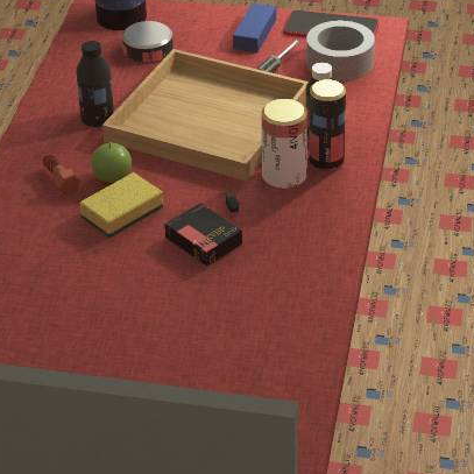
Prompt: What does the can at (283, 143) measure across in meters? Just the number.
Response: 0.06

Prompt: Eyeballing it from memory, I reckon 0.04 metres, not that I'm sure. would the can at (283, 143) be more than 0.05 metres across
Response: Yep.

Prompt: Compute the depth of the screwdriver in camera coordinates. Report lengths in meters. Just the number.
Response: 2.54

